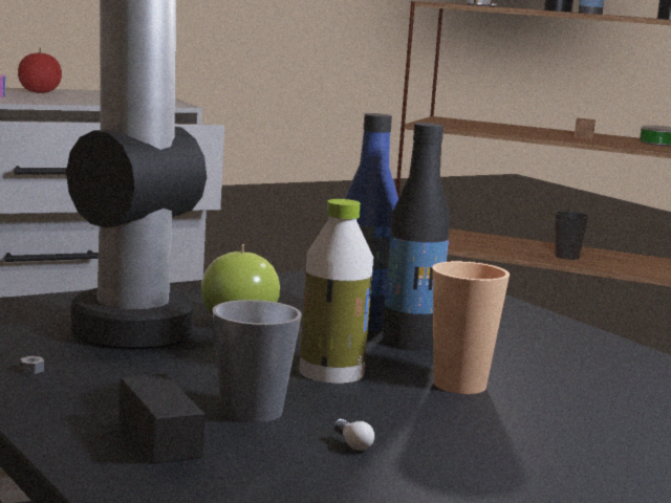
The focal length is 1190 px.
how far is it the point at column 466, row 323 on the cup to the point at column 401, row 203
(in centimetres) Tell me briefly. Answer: That's roughly 17.8 centimeters.
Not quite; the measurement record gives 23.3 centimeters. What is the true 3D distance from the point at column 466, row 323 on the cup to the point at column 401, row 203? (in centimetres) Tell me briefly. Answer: 23.3 centimeters
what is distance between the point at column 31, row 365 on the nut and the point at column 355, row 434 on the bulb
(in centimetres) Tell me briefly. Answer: It comes to 42.2 centimeters.
